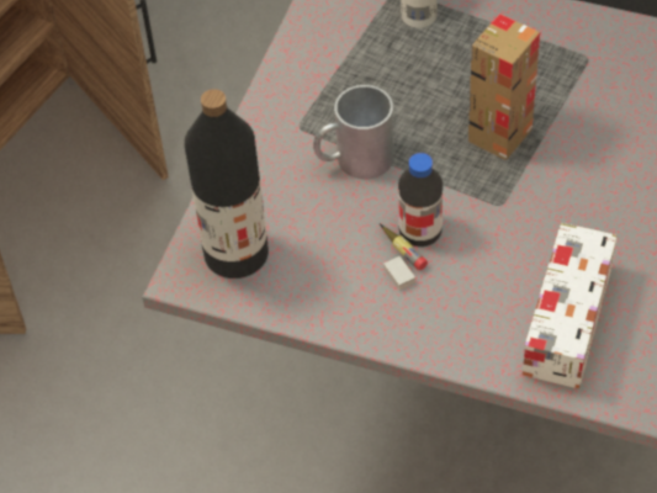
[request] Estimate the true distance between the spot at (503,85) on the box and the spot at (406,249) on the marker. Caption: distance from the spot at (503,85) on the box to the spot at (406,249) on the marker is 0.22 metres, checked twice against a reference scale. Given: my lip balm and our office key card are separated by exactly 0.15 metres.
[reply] The answer is 0.22 metres.
